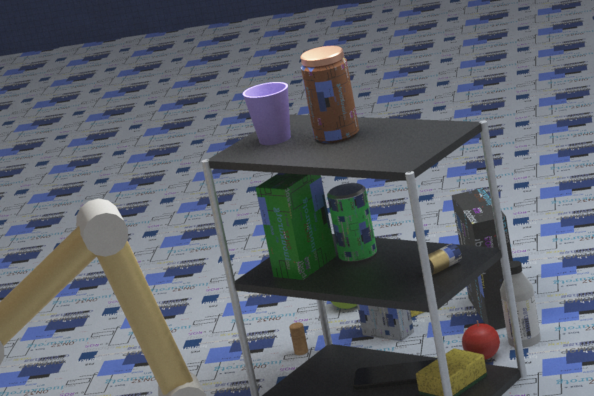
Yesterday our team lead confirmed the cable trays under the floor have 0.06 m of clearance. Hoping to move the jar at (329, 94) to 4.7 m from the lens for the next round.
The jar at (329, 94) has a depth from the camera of 2.96 m.
